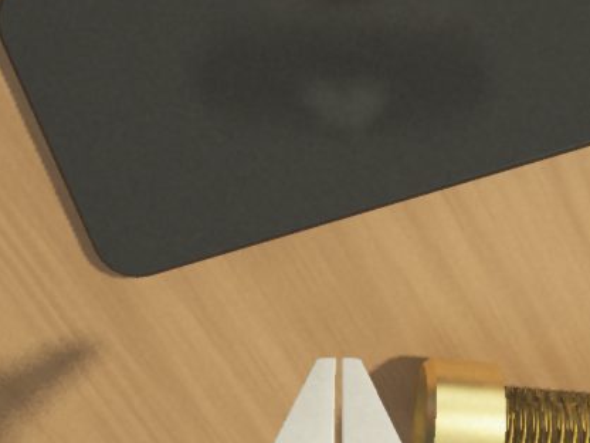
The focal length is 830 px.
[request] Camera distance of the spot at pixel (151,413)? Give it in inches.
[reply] 9.2 in or so.
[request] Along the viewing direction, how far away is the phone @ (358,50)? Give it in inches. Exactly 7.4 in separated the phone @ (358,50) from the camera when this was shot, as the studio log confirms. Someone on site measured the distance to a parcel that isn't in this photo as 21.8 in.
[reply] Depth: 7.4 in.
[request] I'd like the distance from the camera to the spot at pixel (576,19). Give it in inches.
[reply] That's 7.2 in.
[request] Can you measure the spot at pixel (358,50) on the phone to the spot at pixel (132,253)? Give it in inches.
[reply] It comes to 2.9 in.
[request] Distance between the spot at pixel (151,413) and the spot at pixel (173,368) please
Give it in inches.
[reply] It comes to 0.6 in.
